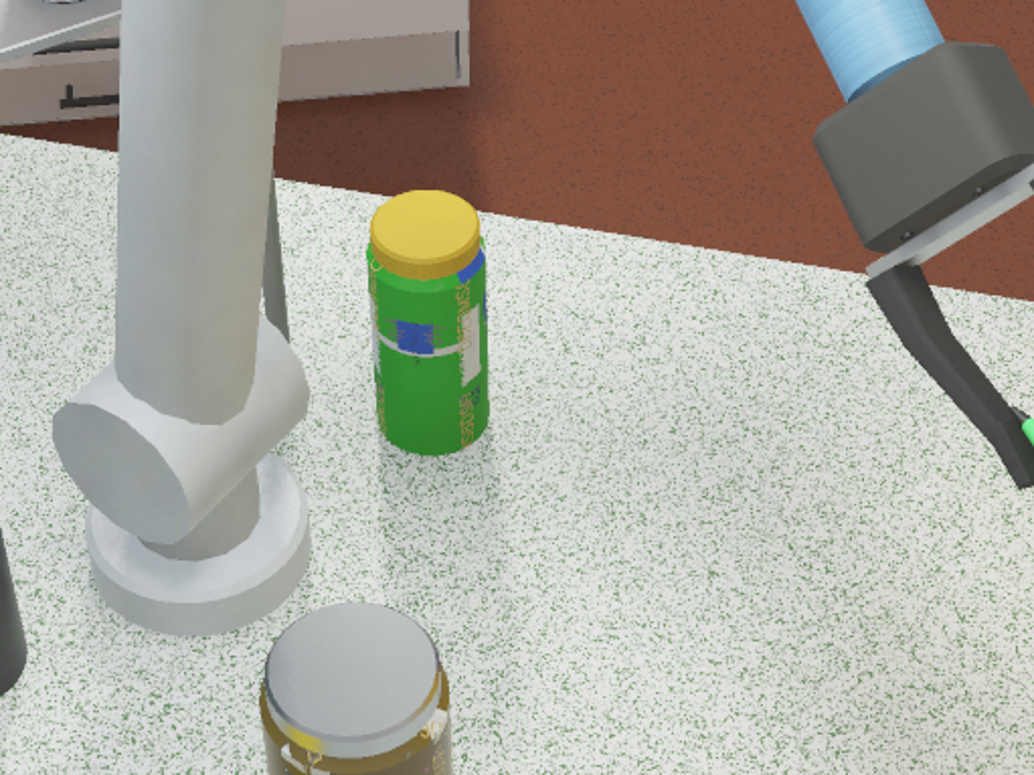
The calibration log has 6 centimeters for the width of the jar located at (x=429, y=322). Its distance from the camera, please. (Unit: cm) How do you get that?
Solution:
True size: about 6.0 cm (as stated)
Edges: (372, 325), (487, 320)
Size in the image = sqrt((487 - 372)^2 + (325 - 320)^2) = 115 px
Focal length: about 2550 px
Depth = focal length * true size / size in the image = 2550 * 6.0 / 115 = 133.0 cm
